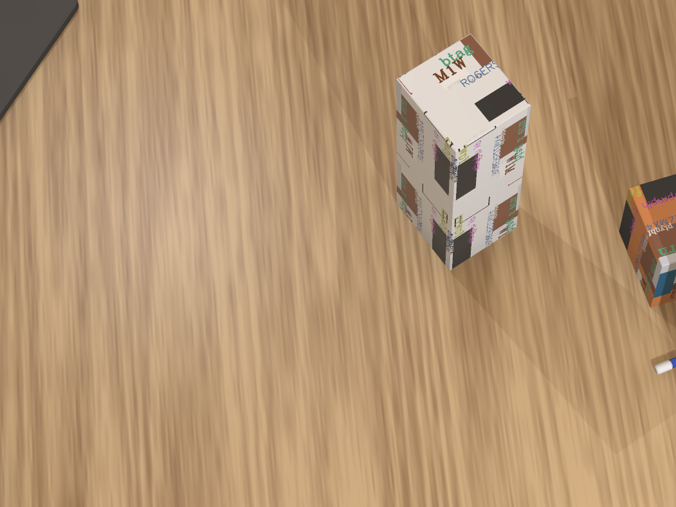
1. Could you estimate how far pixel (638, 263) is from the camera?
1.52 m or so.
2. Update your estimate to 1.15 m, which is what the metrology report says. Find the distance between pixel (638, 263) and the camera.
From what you told me, 1.15 m.
